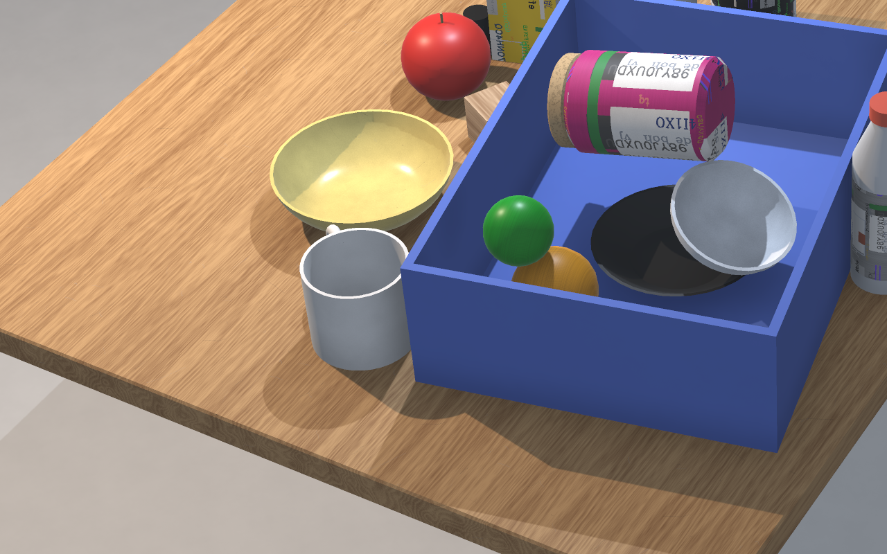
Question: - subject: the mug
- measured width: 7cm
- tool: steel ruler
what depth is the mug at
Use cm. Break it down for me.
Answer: Actual size = 7.0 cm (your figure)
Opposite edges: (304, 298), (403, 296)
Apparent size = sqrt((403 - 304)^2 + (298 - 296)^2) = 99 px
Focal length ≈ 2500 px
Distance = focal length * actual size / apparent size = 2500 * 7.0 / 99 = 176.8 cm
